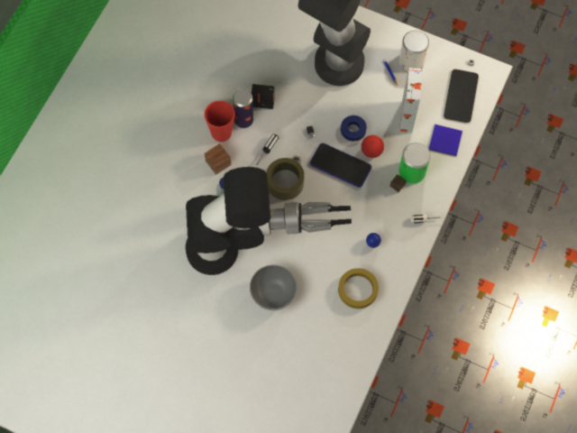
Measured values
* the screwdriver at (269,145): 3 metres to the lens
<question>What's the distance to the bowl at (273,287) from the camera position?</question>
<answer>2.87 metres.</answer>
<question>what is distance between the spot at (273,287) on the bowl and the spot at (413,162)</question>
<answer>0.49 metres.</answer>
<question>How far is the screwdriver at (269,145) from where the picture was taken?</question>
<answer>3 metres.</answer>
